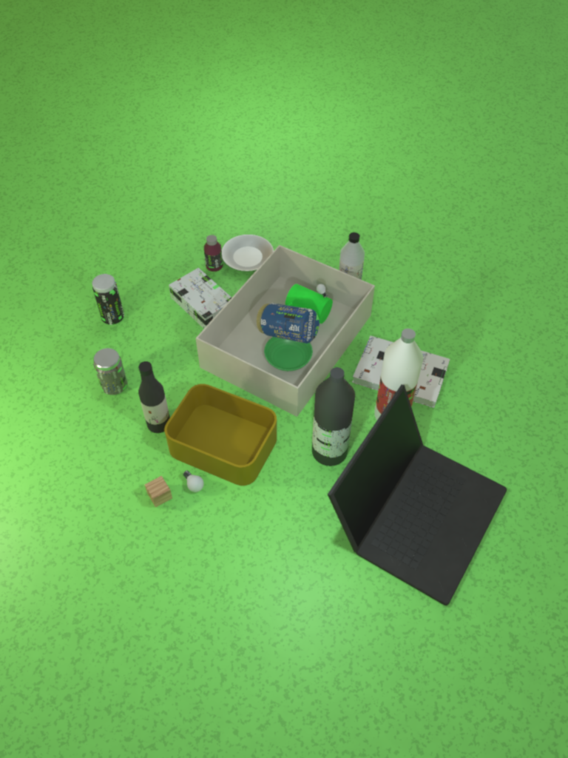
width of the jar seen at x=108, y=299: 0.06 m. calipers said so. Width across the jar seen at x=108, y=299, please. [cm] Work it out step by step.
Physical size ≈ 6.0 cm (given)
There's nothing to calculate: the width is 6.0 cm.
